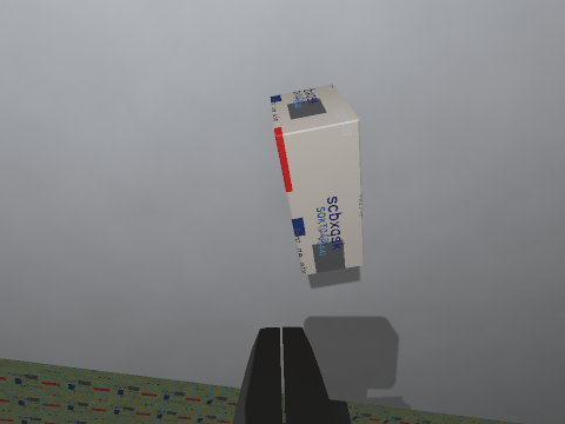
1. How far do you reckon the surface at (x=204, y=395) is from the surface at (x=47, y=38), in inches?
Straight line: 80.6 inches.
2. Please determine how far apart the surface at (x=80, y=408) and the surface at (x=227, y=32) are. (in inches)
That's roughly 92.9 inches.
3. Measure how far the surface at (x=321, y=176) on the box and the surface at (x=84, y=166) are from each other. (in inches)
roughly 7.8 inches
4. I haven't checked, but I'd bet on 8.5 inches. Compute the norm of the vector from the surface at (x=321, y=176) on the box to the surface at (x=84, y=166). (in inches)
Looks like 7.8 inches.
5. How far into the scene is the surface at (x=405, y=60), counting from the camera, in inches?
Looks like 9 inches.
